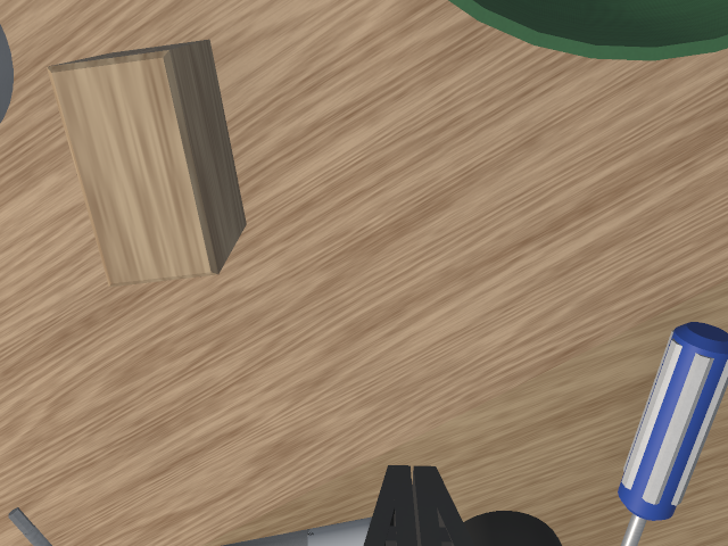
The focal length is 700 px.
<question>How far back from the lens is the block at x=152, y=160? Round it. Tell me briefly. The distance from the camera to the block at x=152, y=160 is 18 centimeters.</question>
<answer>I'll go with the given 18 centimeters.</answer>
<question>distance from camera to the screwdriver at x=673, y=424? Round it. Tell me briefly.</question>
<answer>That's 24 centimeters.</answer>
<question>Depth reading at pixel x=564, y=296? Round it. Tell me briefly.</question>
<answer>25 centimeters.</answer>
